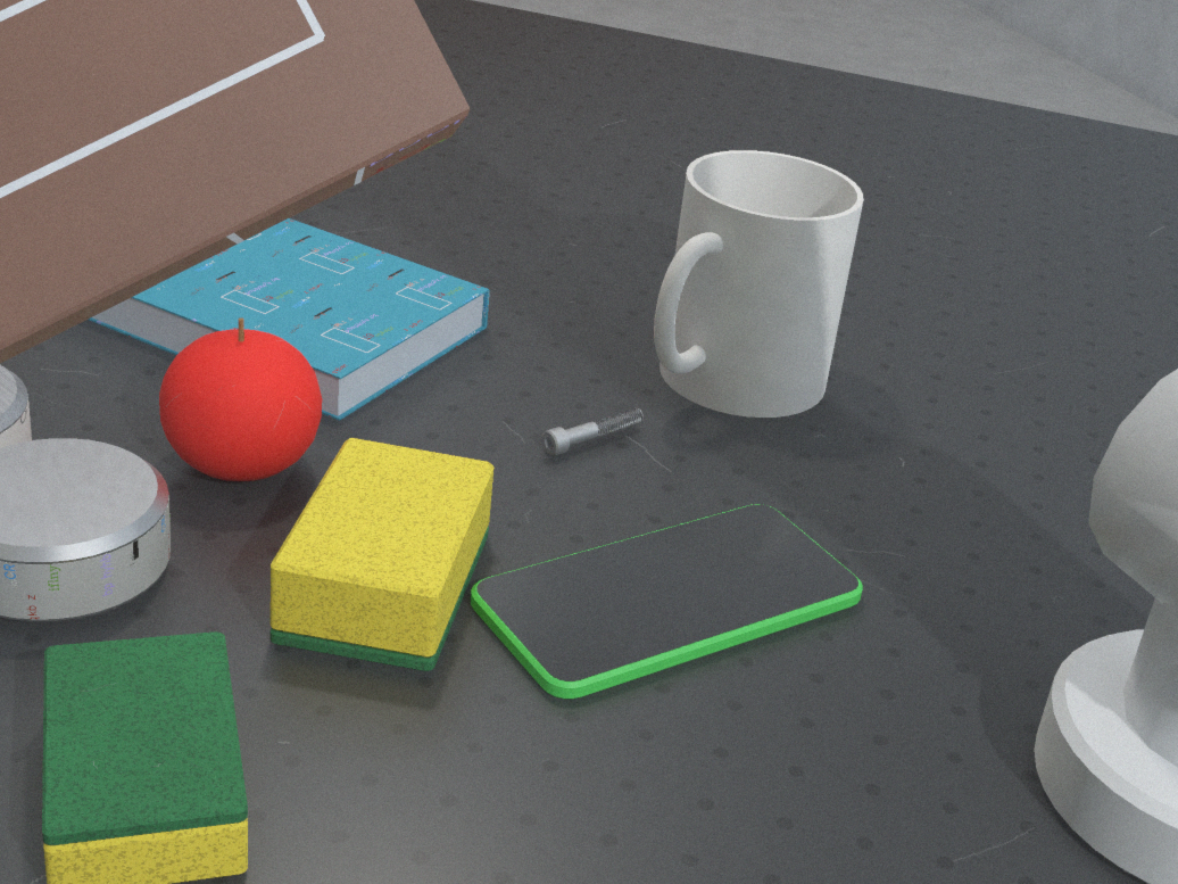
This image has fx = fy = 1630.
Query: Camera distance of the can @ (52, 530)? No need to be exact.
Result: About 0.6 m
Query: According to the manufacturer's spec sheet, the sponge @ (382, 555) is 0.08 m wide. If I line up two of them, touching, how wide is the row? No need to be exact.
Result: 0.16 m
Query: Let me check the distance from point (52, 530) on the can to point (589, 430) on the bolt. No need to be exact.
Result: About 0.27 m
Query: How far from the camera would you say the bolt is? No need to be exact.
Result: About 0.83 m
